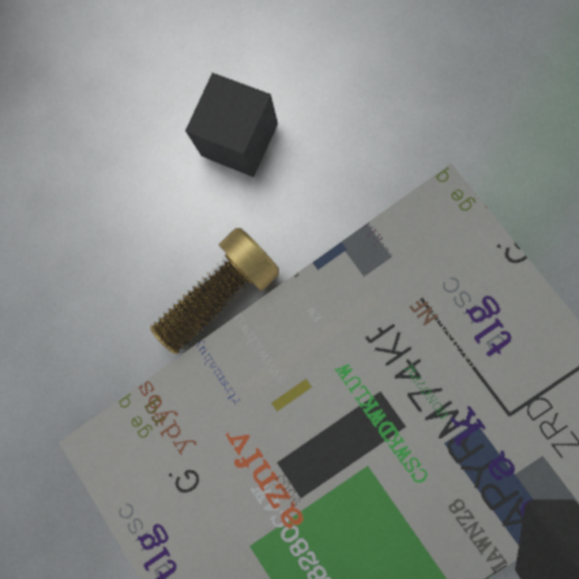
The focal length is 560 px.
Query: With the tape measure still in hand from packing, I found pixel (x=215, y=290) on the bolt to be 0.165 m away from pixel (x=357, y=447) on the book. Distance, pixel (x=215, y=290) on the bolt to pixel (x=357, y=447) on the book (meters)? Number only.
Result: 0.165
